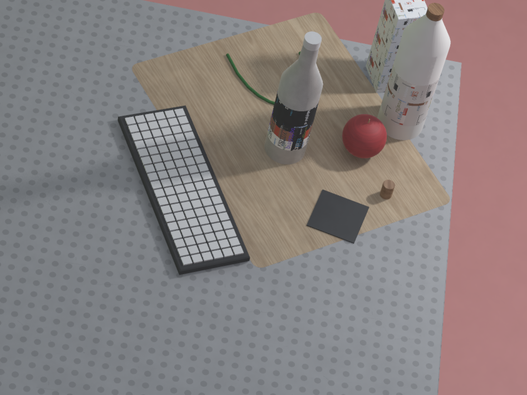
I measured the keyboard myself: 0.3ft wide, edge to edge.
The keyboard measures 0.3ft across.
